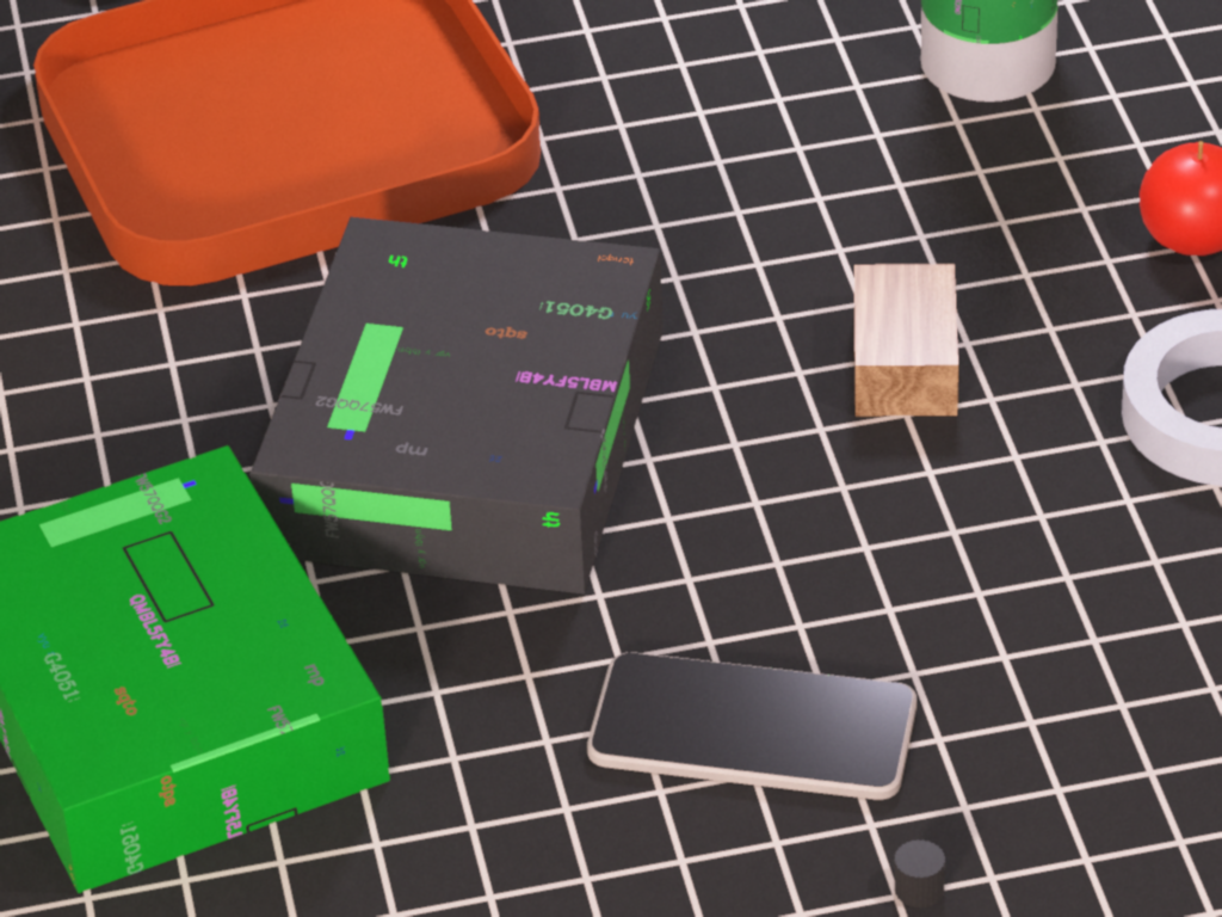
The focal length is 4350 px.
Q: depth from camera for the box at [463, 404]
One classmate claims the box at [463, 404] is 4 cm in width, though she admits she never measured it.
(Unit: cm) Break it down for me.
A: Real span ≈ 18.0 cm
Endpoints: (286, 382), (635, 423)
Apparent span = √((635 - 286)² + (423 - 382)²) = 351 px
Distance from the camera = focal length · real span / apparent span = 4350 · 18.0 / 351 = 223.1 cm
